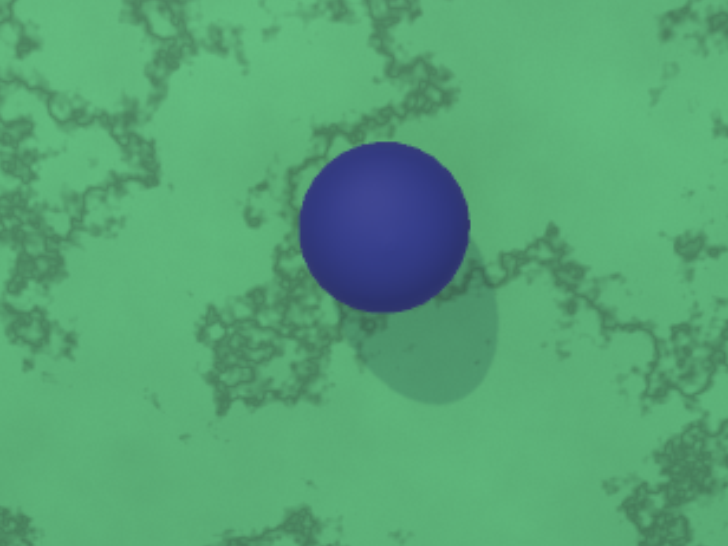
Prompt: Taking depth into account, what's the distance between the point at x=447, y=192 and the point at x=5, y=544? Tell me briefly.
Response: The straight-line distance between the point at x=447, y=192 and the point at x=5, y=544 is 17.1 cm.

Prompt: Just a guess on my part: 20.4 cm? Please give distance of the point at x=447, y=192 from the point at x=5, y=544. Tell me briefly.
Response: The distance from the point at x=447, y=192 to the point at x=5, y=544 is 17.1 cm.

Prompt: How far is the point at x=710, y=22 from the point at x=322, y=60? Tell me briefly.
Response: A string stretched from the point at x=710, y=22 to the point at x=322, y=60 would measure 9.9 cm.

